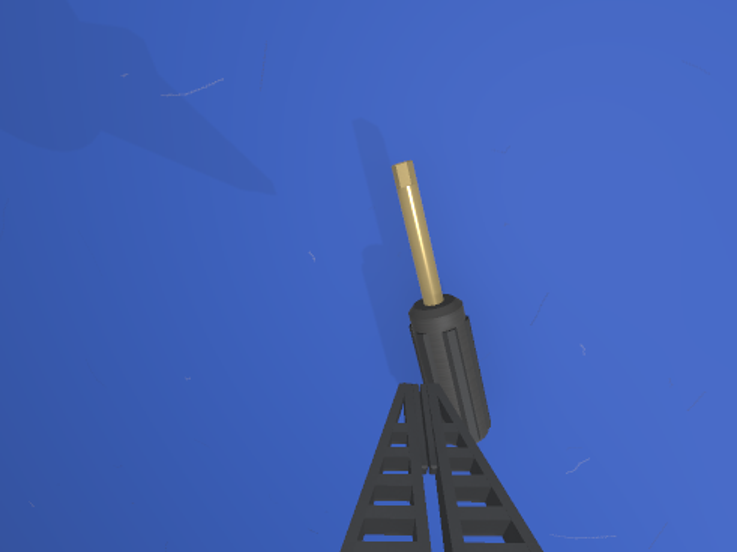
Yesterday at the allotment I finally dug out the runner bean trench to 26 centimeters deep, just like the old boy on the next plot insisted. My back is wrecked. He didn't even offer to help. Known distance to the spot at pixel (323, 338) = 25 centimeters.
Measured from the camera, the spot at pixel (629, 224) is 20 centimeters away.
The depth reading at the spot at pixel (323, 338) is 25 centimeters.
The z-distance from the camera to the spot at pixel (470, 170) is 20 centimeters.
